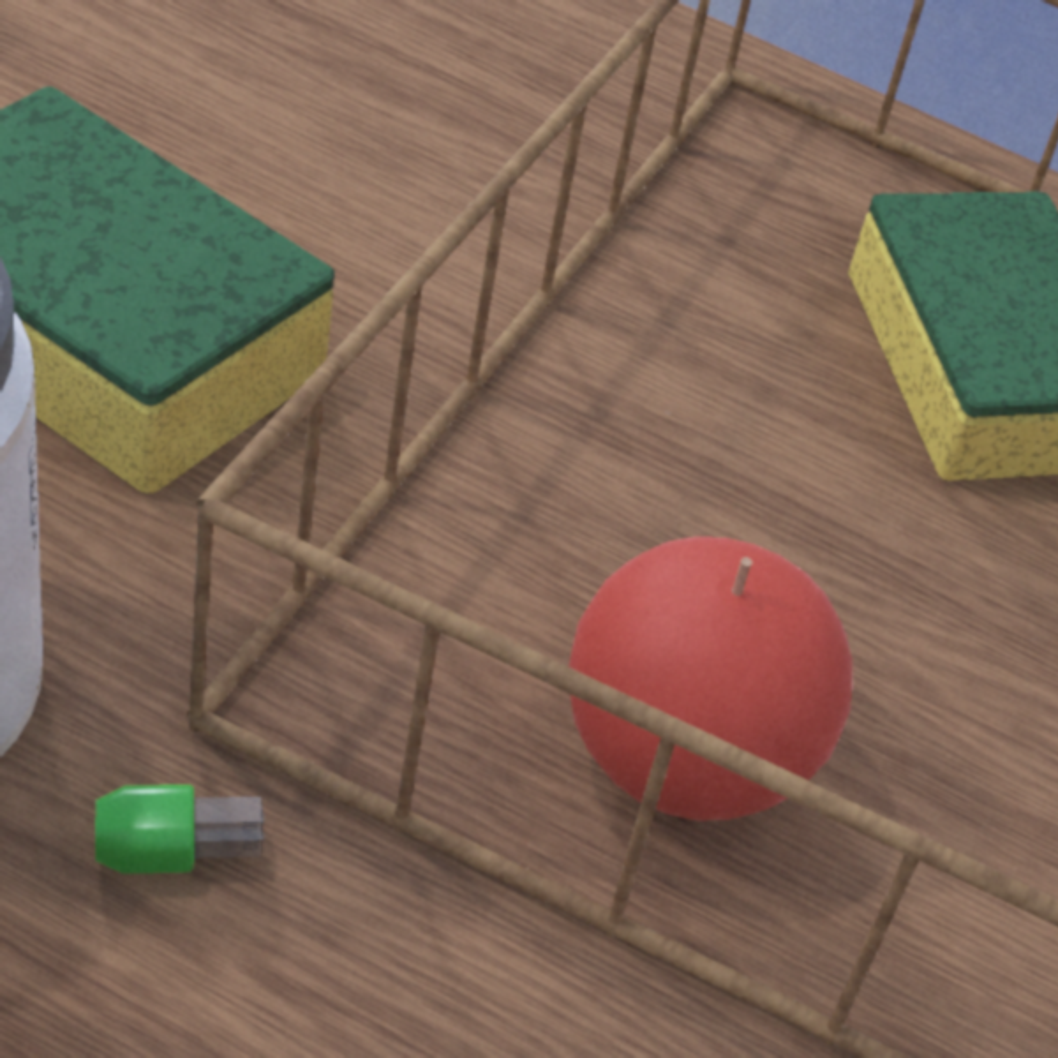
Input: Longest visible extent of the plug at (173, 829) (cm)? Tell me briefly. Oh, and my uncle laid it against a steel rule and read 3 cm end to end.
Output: 3 centimeters.
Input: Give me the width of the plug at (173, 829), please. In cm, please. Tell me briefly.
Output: 1.6 centimeters wide.
